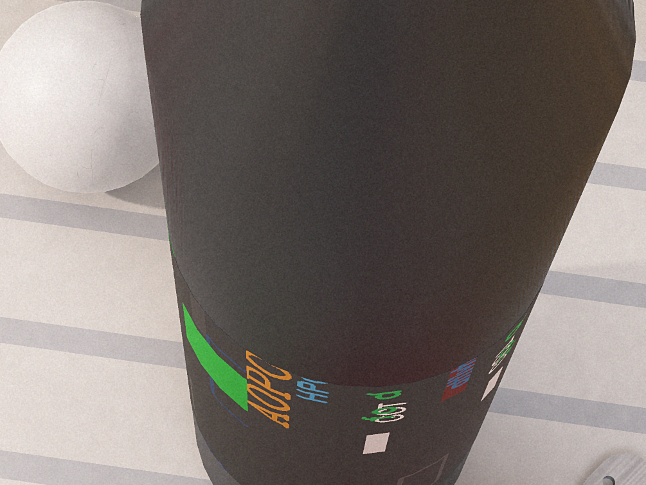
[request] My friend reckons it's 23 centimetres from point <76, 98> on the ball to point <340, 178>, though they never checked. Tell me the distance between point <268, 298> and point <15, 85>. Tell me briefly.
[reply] About 20.2 centimetres, straight-line.
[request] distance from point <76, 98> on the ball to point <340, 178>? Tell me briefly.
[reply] approx 22.9 centimetres
